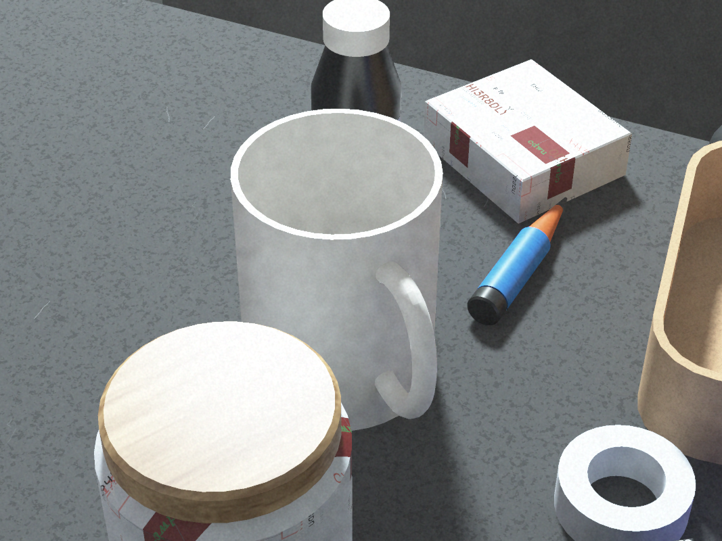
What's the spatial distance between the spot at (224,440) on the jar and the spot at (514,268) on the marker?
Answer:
Around 25.6 cm.
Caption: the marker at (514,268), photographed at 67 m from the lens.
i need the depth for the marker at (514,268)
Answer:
About 67.3 cm, going by the photo. Is 67 m a typo?
